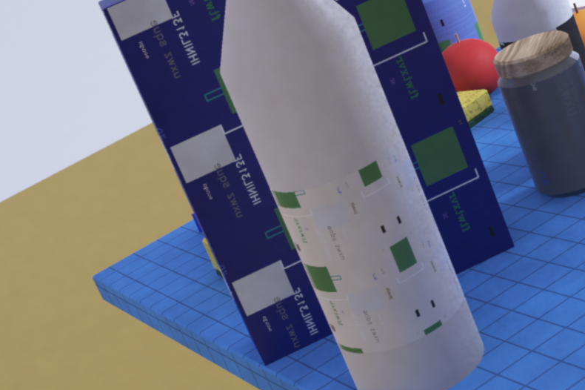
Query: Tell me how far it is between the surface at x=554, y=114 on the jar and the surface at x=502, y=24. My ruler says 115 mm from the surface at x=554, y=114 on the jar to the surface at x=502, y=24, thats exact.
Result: 115 mm
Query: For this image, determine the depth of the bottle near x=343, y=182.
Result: ~757 mm
